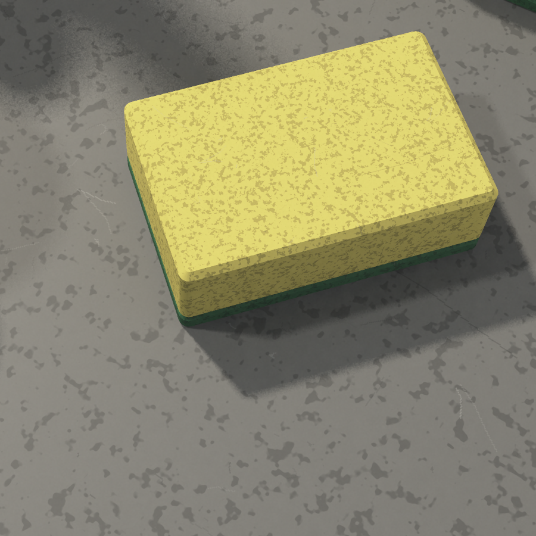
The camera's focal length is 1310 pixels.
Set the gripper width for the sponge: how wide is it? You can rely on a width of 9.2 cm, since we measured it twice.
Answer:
9.2 cm.
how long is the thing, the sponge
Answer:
13.3 cm.
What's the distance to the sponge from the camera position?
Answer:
50.3 cm.
